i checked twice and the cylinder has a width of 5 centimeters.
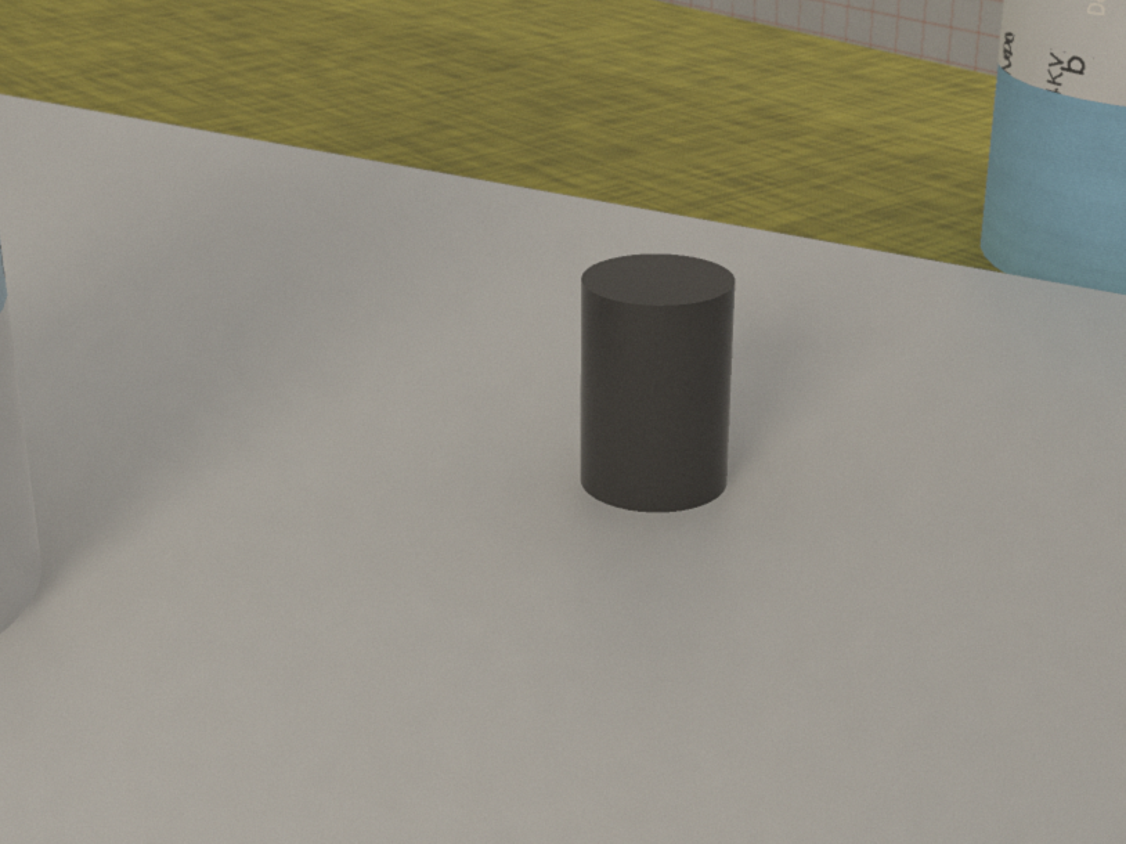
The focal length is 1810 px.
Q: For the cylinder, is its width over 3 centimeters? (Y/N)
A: Y
